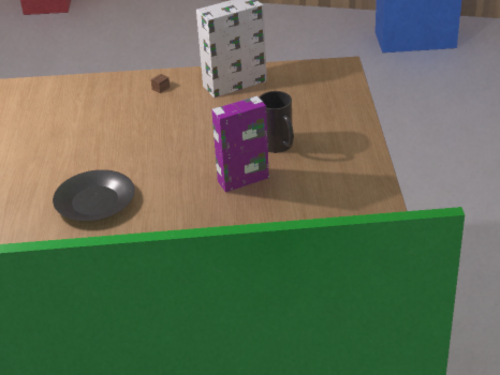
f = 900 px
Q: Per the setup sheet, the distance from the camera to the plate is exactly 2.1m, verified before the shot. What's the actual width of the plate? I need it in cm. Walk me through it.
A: Depth = 210.0 cm, as given
Edge pixels: (54, 204), (133, 185)
Span in the image = √((133 - 54)² + (204 - 185)²) = 81 px
True span = depth × span in the image / focal length = 210.0 × 81 / 900 = 18.9 cm
